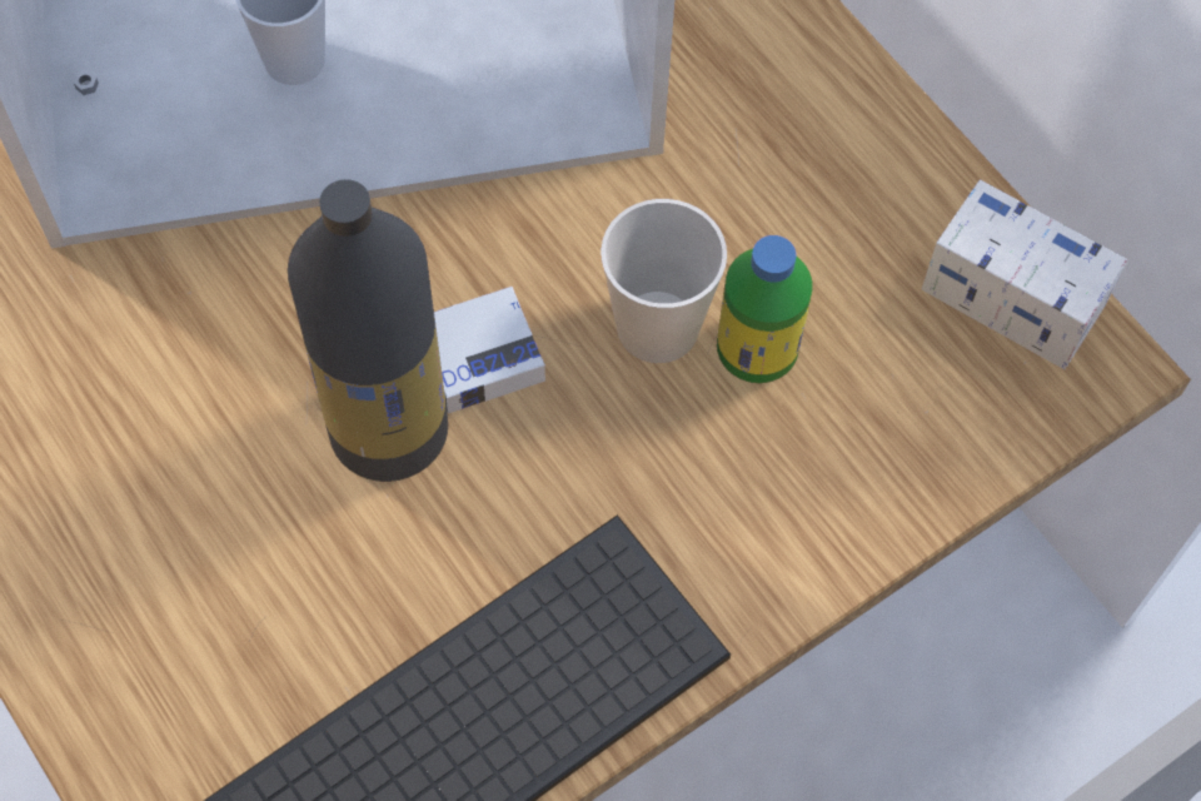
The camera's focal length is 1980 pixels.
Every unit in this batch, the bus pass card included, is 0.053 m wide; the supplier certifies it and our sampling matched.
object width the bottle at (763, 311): 0.06 m
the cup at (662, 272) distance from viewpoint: 1.48 m
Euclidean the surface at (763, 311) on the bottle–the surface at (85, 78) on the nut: 0.58 m
